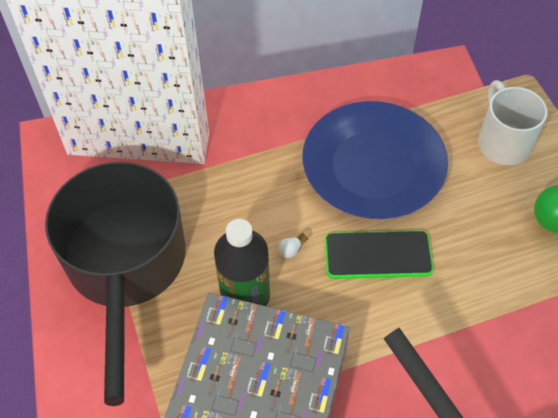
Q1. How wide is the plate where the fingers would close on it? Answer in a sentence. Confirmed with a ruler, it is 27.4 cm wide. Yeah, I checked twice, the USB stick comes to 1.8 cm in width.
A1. It's 27.4 cm, as stated.

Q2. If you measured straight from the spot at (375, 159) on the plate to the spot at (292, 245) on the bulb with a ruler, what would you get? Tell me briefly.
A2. Straight line: 26.3 cm.

